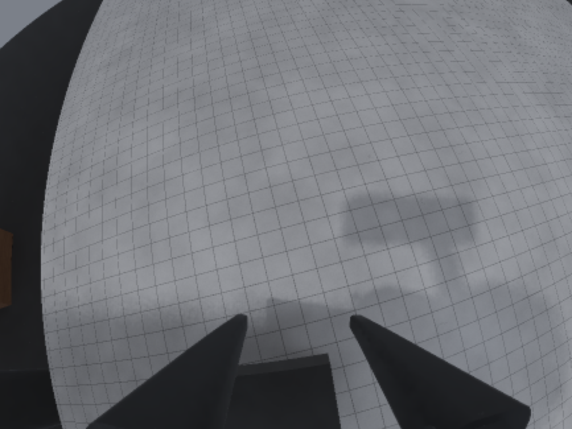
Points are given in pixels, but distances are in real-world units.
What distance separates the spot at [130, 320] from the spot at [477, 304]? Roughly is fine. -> 0.26 m
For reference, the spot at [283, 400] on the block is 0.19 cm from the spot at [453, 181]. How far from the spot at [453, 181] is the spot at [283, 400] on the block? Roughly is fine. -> I think there's been a mix-up: it looks like 0.19 m, not 0.19 cm.
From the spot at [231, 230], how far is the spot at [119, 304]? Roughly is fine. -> 0.11 m
